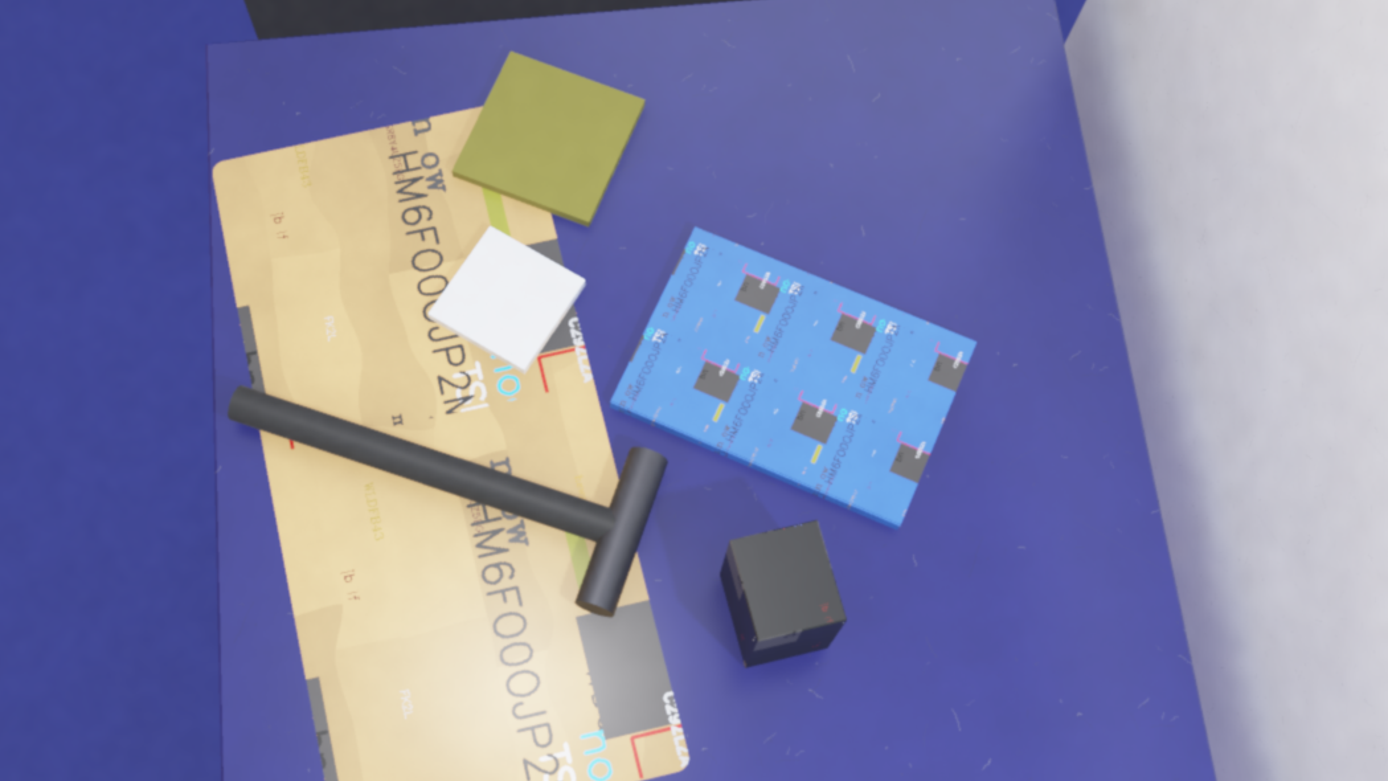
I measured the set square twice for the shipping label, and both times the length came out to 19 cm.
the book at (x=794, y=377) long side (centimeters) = 21
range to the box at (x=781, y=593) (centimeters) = 93
